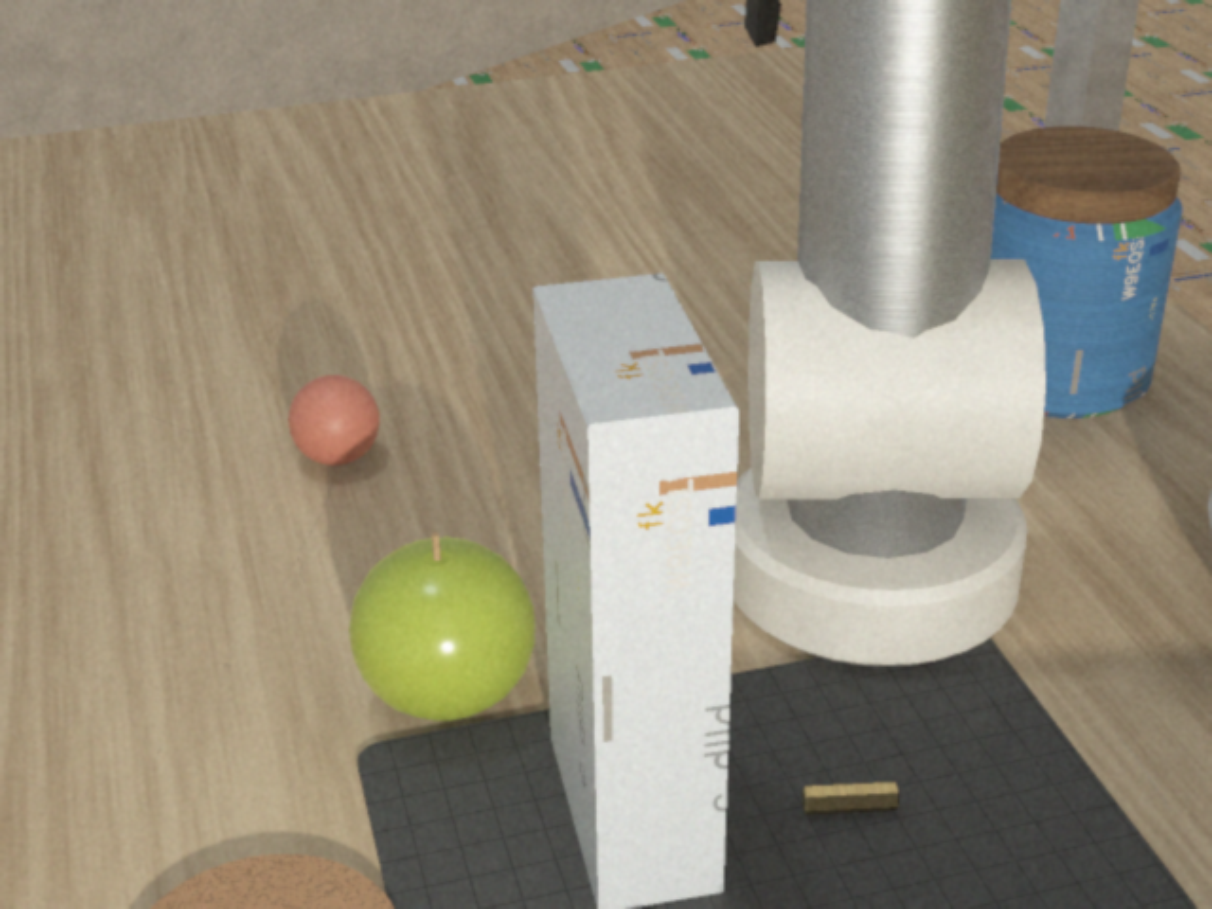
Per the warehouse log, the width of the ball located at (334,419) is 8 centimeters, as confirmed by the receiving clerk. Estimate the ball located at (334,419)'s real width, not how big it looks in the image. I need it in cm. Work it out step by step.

Real size = 8.0 cm (your figure)
No estimate is needed, so the answer is 8.0 cm.
